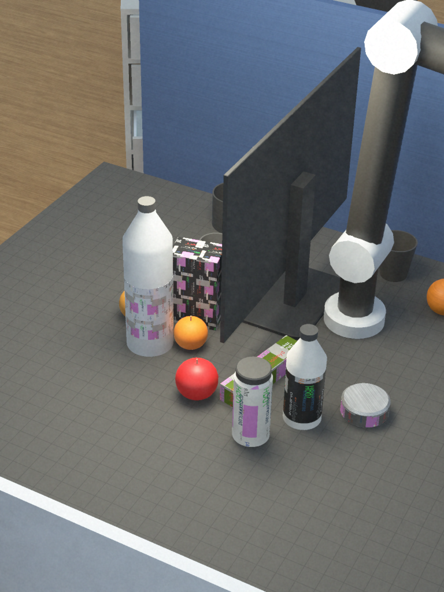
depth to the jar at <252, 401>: 1.87 m
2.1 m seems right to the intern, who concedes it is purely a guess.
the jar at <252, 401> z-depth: 1.87 m
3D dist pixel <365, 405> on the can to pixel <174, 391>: 0.34 m
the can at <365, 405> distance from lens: 1.97 m
